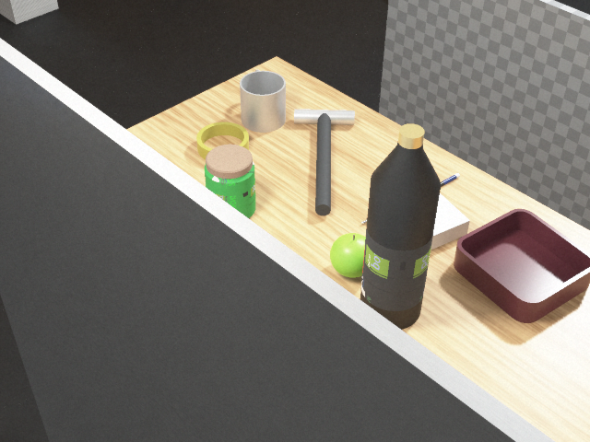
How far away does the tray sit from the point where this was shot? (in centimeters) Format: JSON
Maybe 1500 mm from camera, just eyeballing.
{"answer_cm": 126.7}

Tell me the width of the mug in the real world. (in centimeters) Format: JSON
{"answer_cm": 7.9}

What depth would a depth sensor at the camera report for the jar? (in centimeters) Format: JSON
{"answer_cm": 127}

